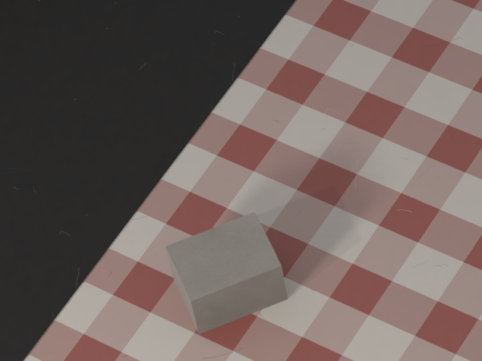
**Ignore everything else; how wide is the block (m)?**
Around 0.05 m.

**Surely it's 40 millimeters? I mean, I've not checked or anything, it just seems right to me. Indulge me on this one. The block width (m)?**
Around 0.05 m.

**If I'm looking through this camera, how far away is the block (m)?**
Around 1.26 m.

